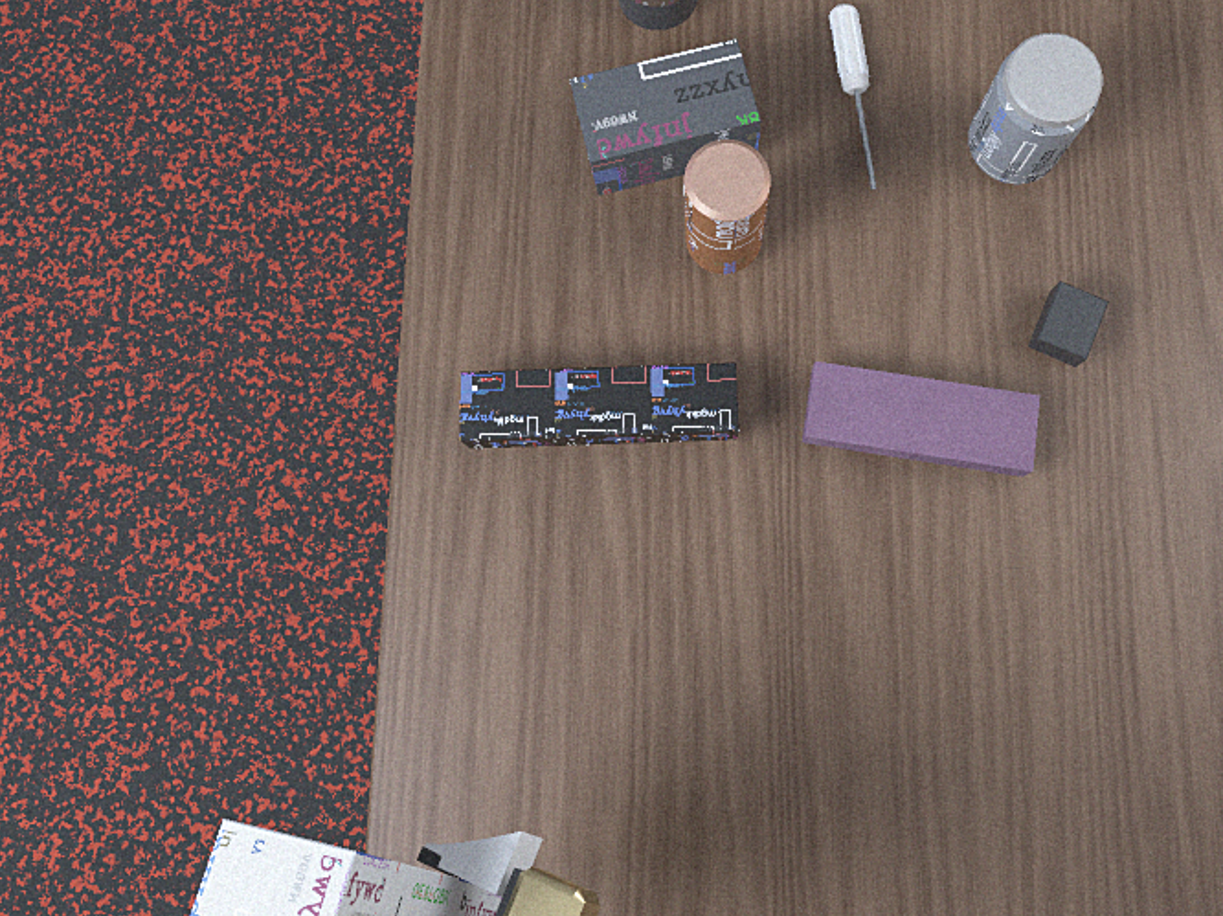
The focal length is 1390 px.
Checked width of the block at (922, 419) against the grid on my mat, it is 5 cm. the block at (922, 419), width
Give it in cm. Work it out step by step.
True size = 5.0 cm (your figure)
So the width is 5.0 cm.
